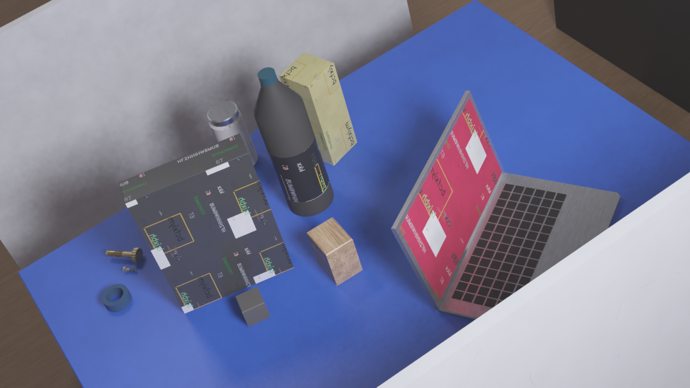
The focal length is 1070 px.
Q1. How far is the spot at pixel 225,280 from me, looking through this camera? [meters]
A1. 1.8 m.

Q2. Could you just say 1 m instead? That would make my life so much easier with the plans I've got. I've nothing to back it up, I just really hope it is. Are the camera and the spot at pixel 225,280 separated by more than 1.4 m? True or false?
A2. True.

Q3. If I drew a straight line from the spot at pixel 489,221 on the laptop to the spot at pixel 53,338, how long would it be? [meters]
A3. 1.4 m.

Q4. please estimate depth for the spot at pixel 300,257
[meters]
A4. 1.9 m.

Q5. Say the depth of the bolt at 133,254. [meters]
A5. 2 m.

